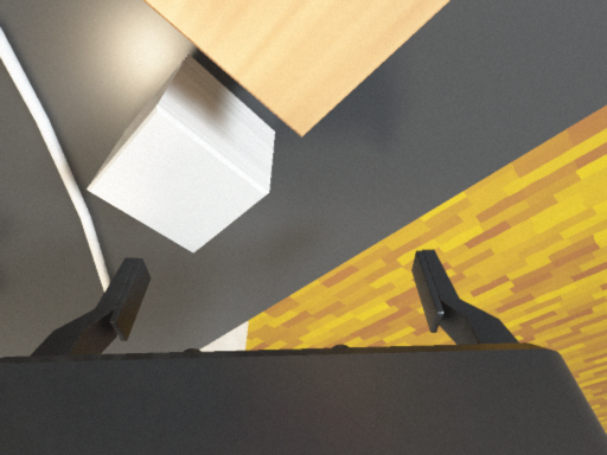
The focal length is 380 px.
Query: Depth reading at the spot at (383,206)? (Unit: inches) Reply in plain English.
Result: Estimated at 6.9in.
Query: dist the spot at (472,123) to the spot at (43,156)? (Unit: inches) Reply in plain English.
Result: It's about 6.8in.
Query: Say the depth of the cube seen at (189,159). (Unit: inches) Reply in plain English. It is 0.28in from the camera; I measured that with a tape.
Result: About 4.4in, going by the photo. Is 0.28in a typo?
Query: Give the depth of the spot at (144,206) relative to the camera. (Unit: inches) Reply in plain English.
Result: Maybe 4.8in.
